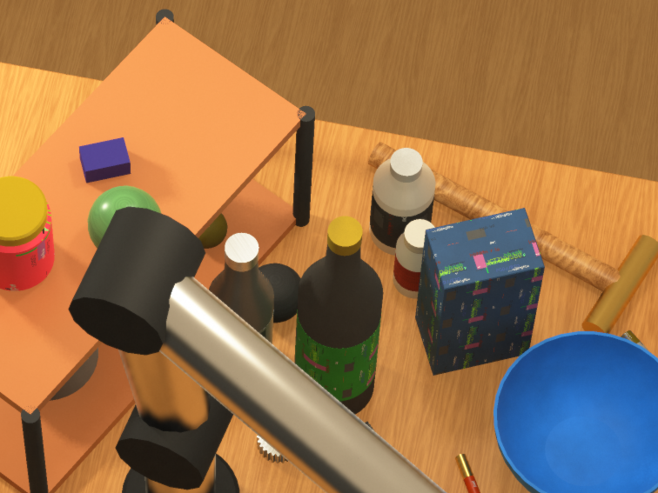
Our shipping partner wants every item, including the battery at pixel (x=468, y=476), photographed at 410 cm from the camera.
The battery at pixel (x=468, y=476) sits 309 cm from the camera.
